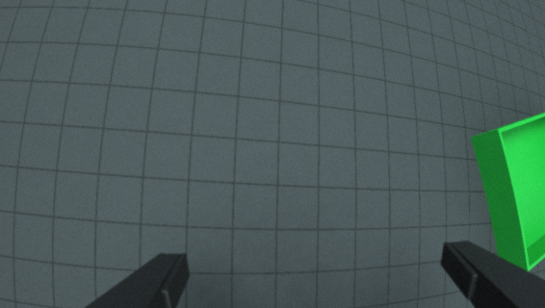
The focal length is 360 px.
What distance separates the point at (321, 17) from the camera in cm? About 20 cm.
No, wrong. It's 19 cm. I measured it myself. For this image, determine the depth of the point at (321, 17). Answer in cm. No need to estimate: it's 19 cm.
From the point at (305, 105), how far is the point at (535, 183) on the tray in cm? I get 19 cm.
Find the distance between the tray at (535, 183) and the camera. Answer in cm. Depth: 22 cm.
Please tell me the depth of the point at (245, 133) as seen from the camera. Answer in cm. That's 17 cm.
